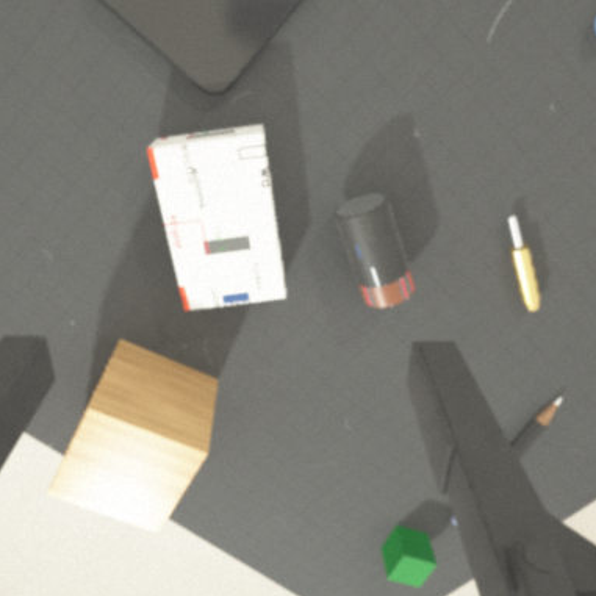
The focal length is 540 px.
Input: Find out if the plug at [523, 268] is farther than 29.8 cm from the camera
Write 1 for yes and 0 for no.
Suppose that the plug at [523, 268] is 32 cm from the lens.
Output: 1
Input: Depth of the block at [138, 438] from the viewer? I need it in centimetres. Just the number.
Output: 29
